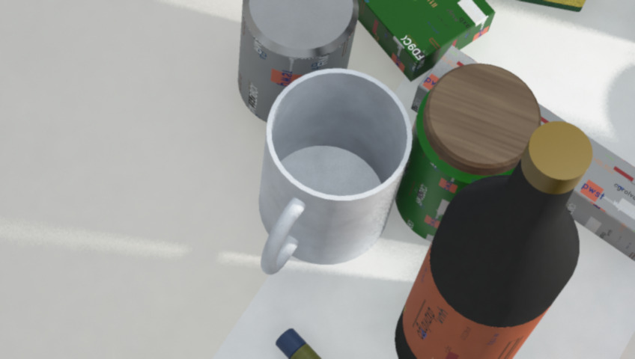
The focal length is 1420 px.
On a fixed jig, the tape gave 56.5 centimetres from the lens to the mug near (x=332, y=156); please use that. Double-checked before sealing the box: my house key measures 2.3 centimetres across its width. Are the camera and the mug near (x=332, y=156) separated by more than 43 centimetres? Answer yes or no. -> yes
